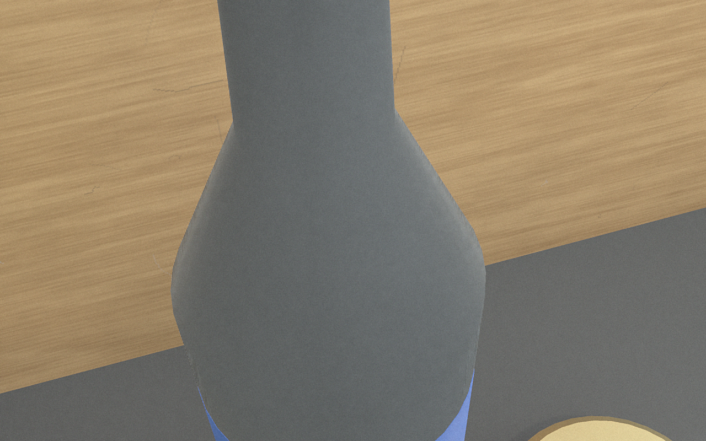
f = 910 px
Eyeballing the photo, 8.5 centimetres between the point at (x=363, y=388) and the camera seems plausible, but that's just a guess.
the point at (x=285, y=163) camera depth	16.8 centimetres
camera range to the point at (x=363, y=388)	19.5 centimetres
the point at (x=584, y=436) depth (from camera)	35.3 centimetres
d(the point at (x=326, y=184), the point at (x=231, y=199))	2.2 centimetres
